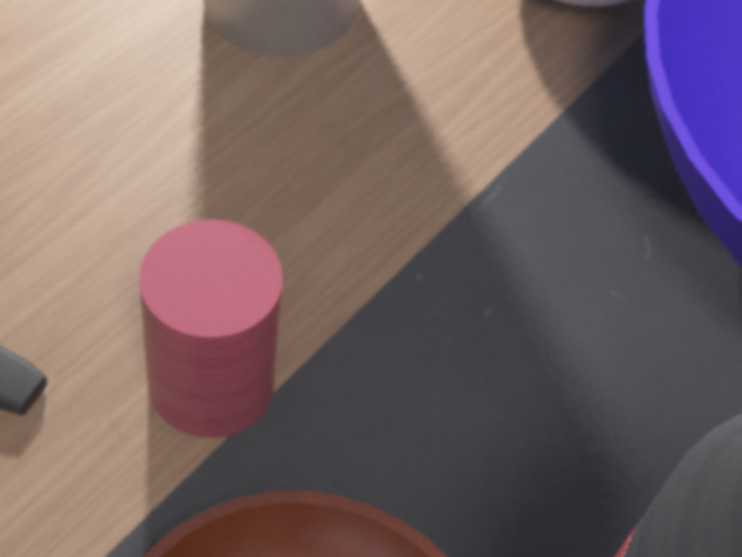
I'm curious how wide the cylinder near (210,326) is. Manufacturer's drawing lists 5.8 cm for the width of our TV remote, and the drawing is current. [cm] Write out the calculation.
Depth ≈ 29.5 cm
Endpoints: (144, 329), (277, 329)
Size in pixels = 277 - 144 = 133 px
Focal length ≈ 1280 px
Real size = depth · size in pixels / focal length = 29.5 · 133 / 1280 = 3.1 cm
